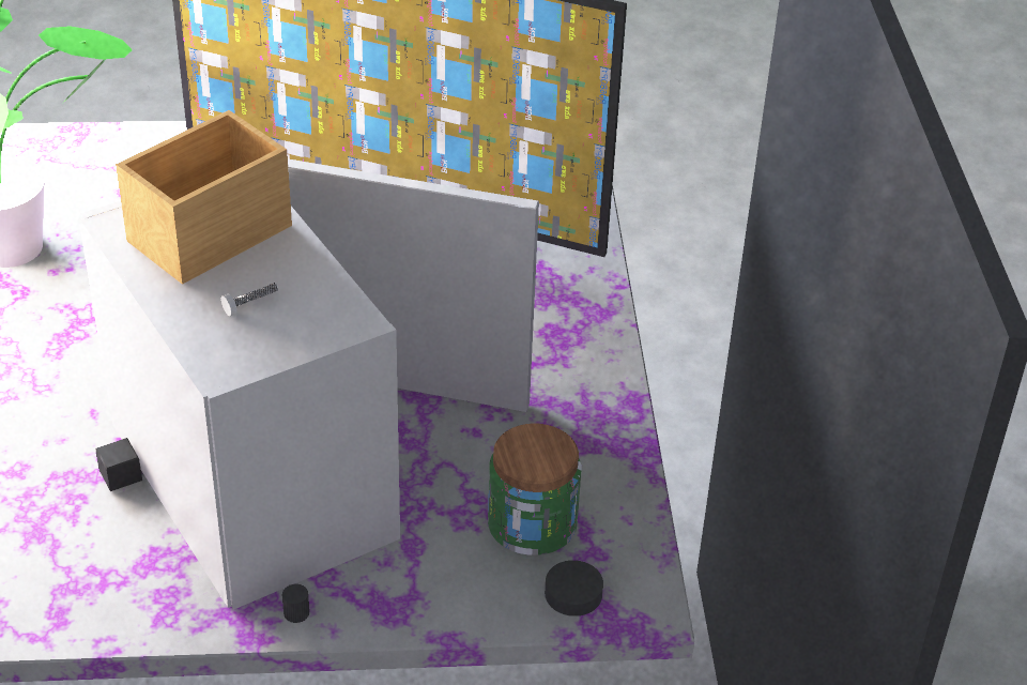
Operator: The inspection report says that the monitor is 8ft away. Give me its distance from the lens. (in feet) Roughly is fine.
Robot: 8
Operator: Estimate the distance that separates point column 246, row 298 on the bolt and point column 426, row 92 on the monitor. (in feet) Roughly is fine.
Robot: 2
